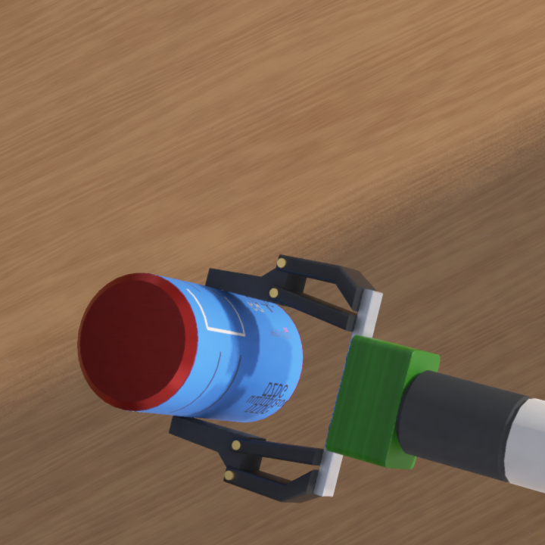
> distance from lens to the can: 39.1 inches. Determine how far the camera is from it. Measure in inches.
39.1
